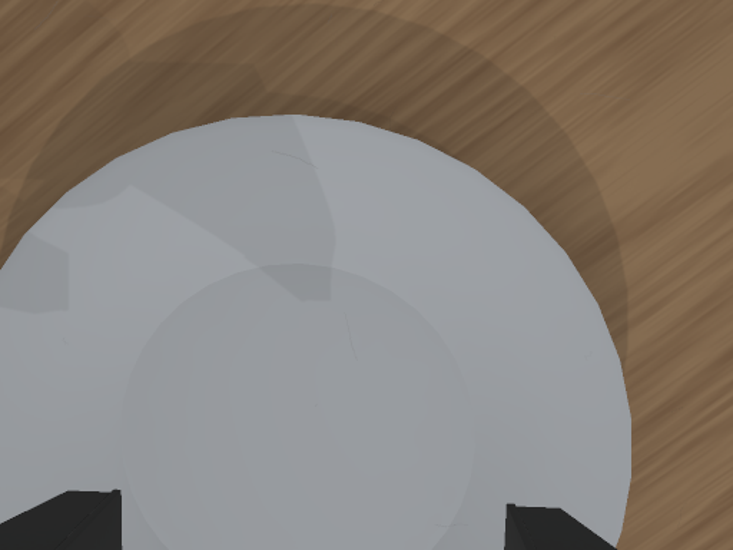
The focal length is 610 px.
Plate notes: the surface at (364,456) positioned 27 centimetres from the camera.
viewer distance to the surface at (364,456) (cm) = 27
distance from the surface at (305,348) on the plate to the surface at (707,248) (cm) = 17.9
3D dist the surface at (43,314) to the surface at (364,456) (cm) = 14.8
